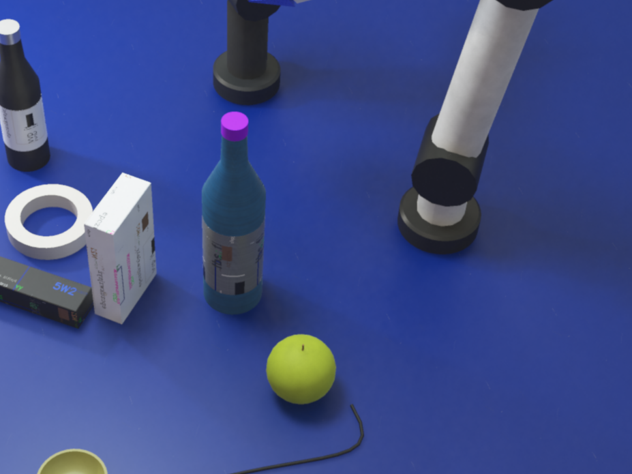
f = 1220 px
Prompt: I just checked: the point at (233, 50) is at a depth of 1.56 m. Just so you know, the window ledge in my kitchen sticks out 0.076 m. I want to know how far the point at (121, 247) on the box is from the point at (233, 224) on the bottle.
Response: around 0.12 m

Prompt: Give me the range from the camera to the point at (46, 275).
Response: around 1.35 m

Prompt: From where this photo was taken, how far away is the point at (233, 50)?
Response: 1.56 m

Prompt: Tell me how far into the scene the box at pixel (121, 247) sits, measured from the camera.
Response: around 1.27 m

